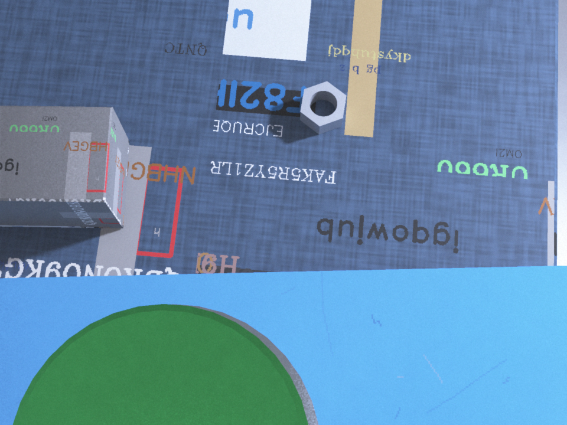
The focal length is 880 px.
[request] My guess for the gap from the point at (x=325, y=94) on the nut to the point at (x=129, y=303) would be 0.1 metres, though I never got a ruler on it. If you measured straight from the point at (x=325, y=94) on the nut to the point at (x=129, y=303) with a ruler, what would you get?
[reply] 0.128 metres
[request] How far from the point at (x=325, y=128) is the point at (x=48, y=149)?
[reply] 0.122 metres
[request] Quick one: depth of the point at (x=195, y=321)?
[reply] 0.221 metres
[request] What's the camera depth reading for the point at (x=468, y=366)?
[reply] 0.367 metres
